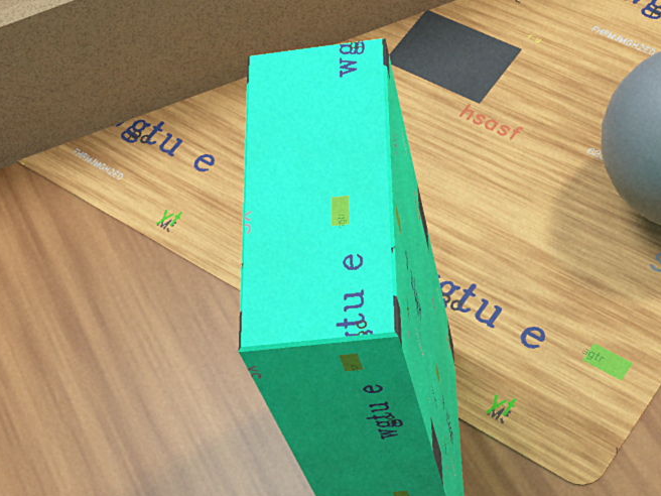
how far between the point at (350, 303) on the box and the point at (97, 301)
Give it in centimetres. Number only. 24.2
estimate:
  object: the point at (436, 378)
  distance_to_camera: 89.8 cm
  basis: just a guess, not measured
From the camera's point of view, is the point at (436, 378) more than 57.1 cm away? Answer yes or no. no
